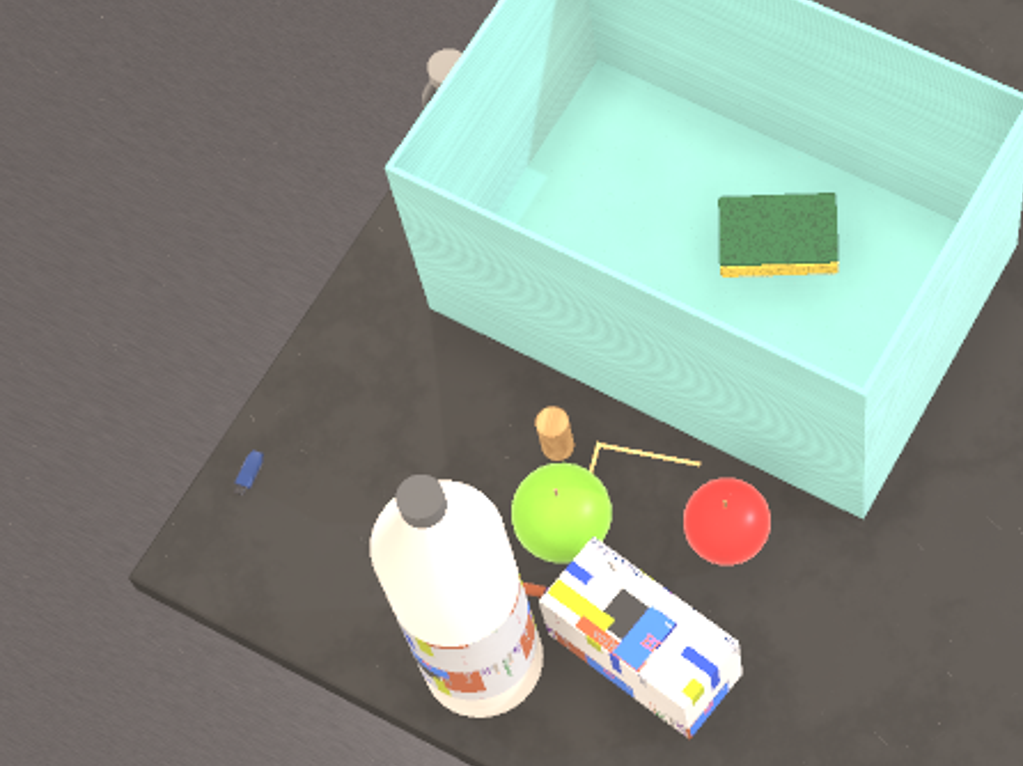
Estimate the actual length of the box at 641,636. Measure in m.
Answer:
0.14 meters
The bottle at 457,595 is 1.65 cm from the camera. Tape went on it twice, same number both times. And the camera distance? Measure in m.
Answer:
1.65 cm can't be right. It looks like about 1.65 meters.
